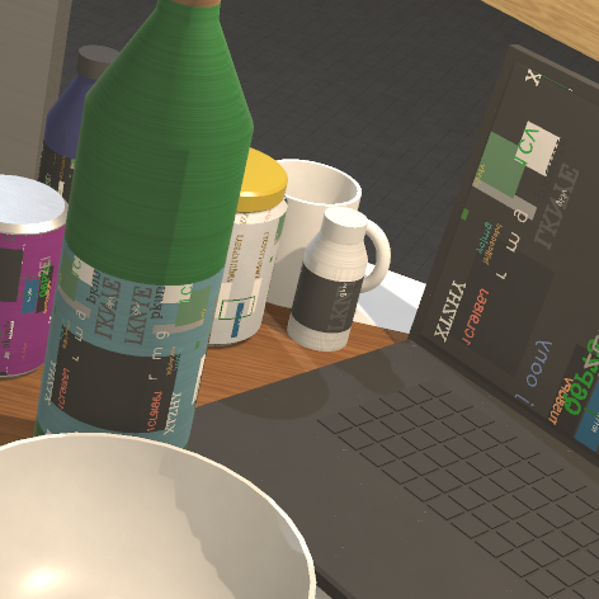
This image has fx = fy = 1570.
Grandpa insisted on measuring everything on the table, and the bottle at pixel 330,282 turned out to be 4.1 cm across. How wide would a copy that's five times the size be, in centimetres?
That would be 20.5 cm.
